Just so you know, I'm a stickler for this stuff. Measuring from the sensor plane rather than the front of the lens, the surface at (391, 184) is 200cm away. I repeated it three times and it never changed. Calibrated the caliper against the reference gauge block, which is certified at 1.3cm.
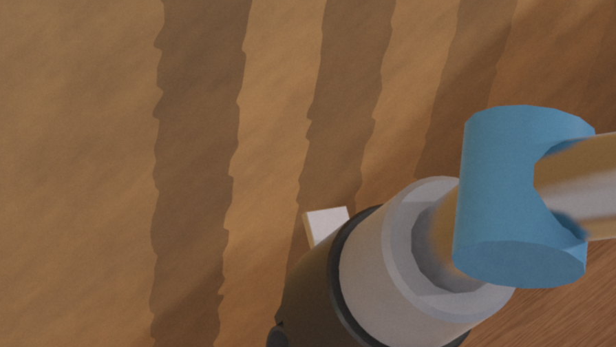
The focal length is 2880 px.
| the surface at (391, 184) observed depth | 200cm |
